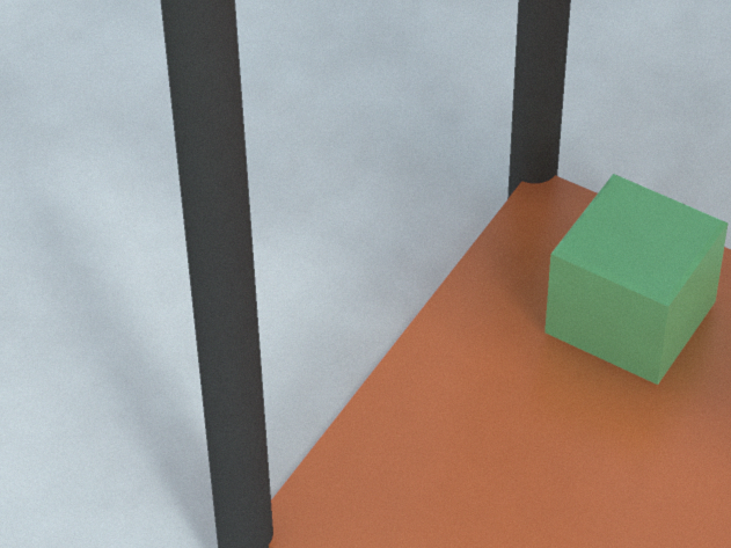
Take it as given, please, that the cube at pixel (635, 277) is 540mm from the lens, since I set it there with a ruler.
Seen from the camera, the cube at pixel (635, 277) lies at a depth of 540mm.
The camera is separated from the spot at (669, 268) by 542mm.
